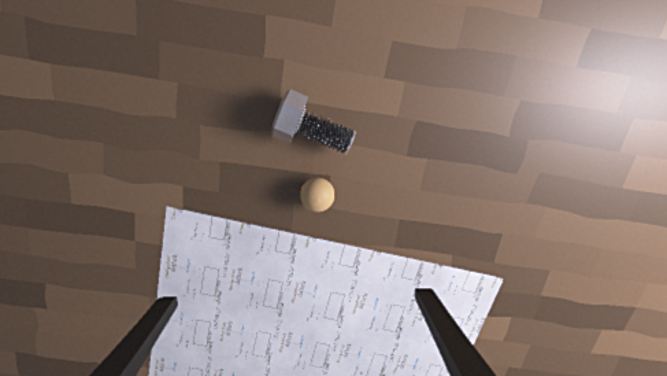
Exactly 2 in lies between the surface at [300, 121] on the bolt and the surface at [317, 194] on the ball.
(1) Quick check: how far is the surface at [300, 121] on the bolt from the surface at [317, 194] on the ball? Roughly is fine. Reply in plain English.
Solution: The answer is 2 in.
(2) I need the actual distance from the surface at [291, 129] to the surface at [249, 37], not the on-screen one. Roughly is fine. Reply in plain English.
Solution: I get 3 in.
